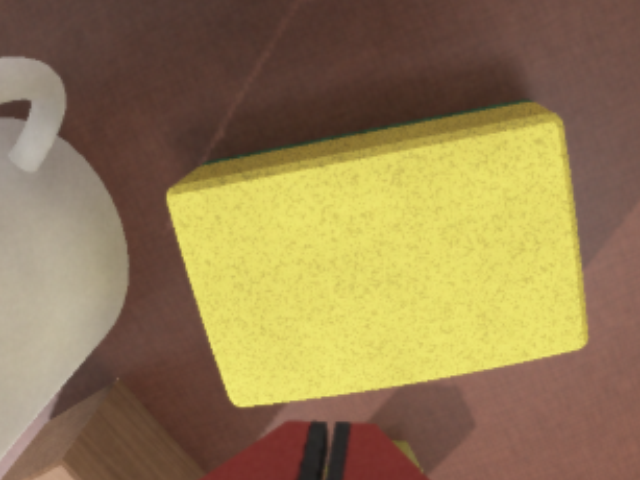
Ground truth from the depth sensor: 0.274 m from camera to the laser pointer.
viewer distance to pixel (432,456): 0.223 m
